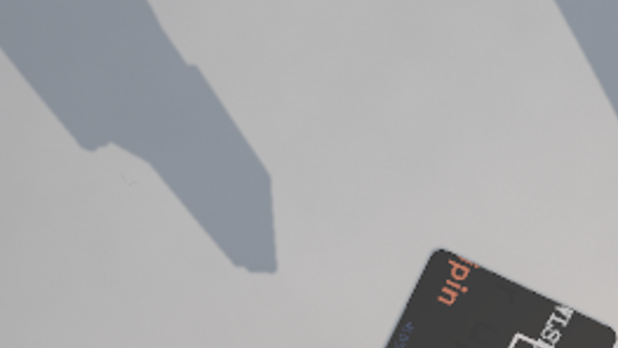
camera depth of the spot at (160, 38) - 0.199 m
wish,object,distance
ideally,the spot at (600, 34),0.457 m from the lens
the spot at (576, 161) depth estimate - 0.184 m
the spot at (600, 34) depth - 0.179 m
